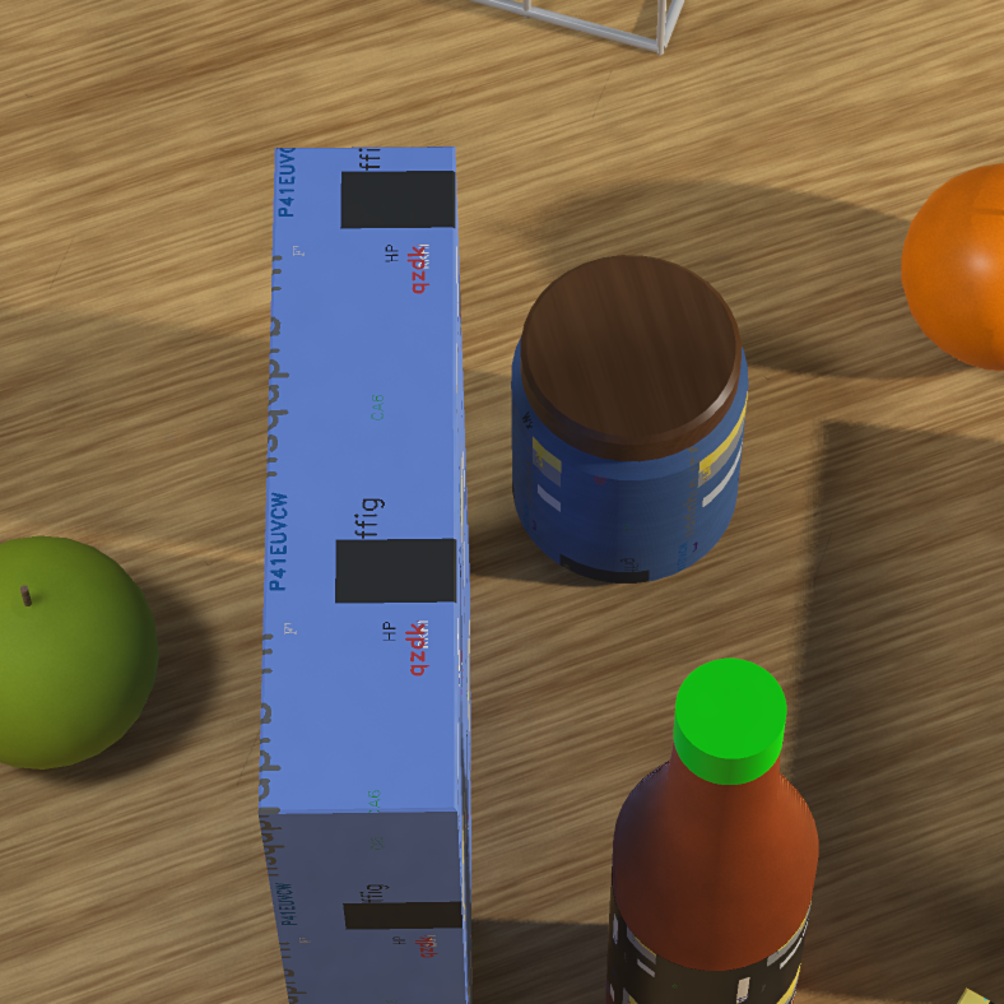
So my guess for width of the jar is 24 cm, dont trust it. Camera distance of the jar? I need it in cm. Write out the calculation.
Real size ≈ 7.6 cm
Endpoints: (511, 419), (744, 419)
Apparent size = 744 − 511 = 233 px
Focal length ≈ 3680 px
Distance from the camera = focal length × real size / apparent size = 3680 × 7.6 / 233 = 120.0 cm
